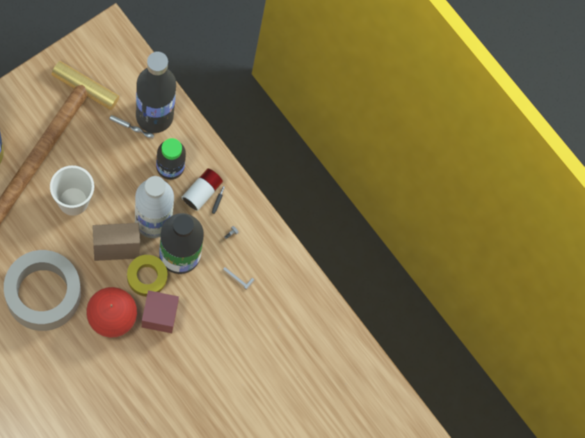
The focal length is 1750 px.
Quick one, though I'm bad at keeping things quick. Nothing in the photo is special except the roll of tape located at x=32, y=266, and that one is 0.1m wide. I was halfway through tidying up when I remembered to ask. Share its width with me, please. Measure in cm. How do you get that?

Actual size: about 10.0 cm (from the question)
No estimate is needed, so the answer is 10.0 cm.
